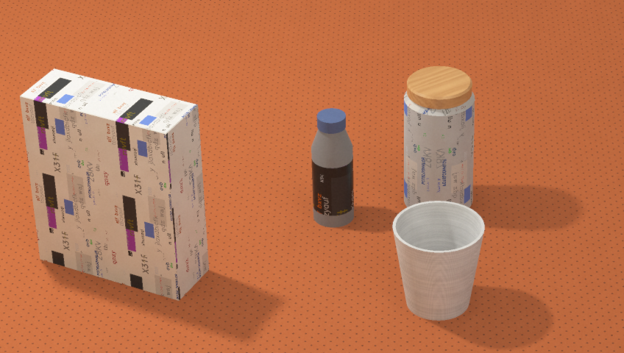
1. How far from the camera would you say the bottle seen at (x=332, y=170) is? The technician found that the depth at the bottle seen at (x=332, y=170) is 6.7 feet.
6.7 feet
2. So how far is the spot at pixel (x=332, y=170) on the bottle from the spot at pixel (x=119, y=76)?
about 1.4 feet
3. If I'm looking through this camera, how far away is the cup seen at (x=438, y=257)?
about 6.2 feet
